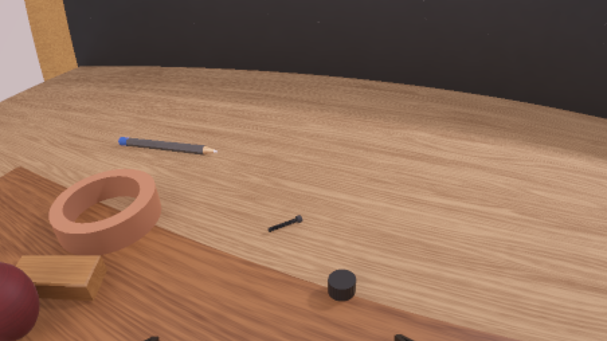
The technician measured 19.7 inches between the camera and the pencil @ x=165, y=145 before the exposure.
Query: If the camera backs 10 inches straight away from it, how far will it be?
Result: 29.7 inches
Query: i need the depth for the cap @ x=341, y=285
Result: 10.7 inches
